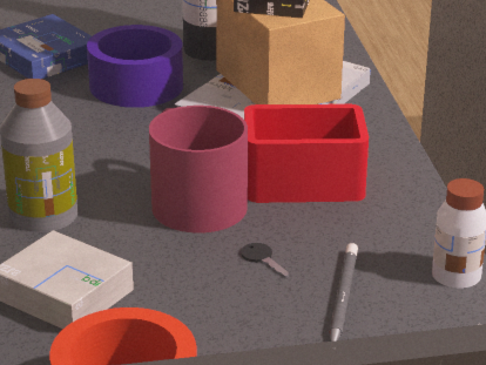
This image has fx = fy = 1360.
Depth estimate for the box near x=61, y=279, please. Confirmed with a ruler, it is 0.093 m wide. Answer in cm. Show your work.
Actual size: about 9.3 cm (your figure)
Opposite edges: (8, 259), (114, 302)
Size in pixels = sqrt((114 - 8)^2 + (302 - 259)^2) = 114 px
Depth = focal length * actual size / size in pixels = 1360 * 9.3 / 114 = 110.9 cm
